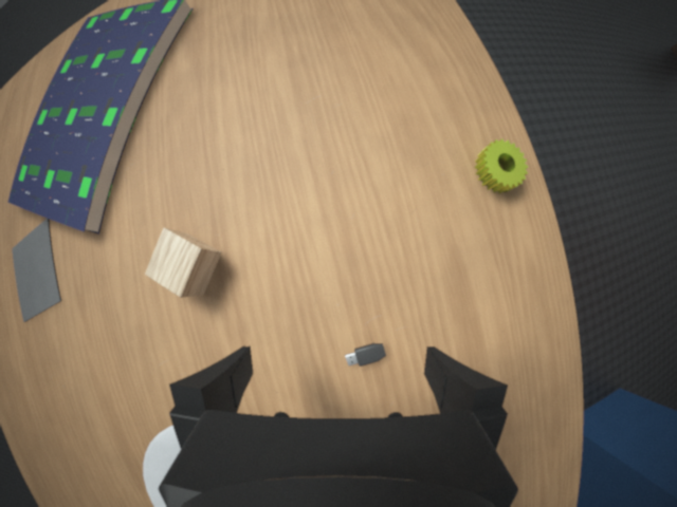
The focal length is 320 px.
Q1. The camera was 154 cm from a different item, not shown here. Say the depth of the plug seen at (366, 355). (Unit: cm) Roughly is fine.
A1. 20 cm.

